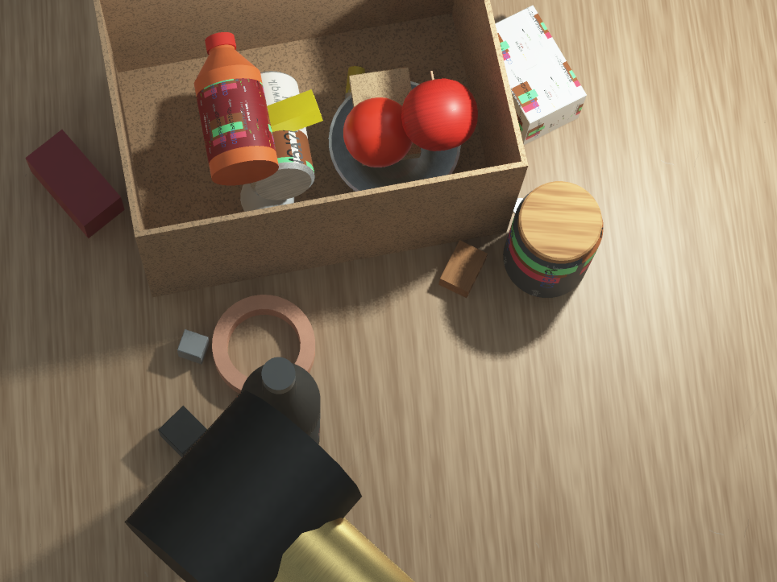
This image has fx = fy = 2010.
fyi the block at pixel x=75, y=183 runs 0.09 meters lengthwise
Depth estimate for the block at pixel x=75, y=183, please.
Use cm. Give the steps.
Real size ≈ 9.0 cm (from the question)
Endpoints: (42, 145), (108, 222)
Apparent size = sqrt((108 - 42)^2 + (222 - 145)^2) = 101 px
Distance from the camera = focal length * real size / apparent size = 2010 * 9.0 / 101 = 179.1 cm
